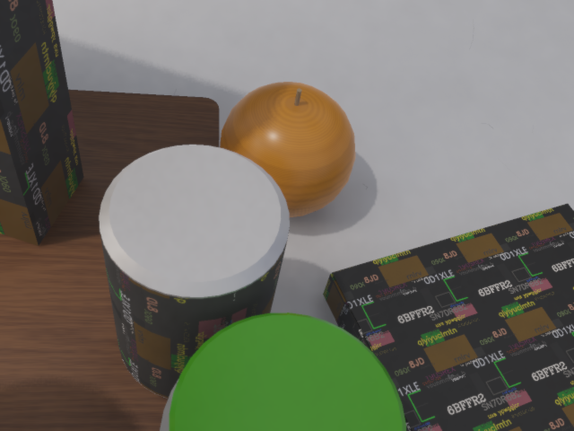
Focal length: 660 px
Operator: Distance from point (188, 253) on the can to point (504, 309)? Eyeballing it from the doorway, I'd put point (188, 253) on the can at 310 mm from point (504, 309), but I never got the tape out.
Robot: 190 mm
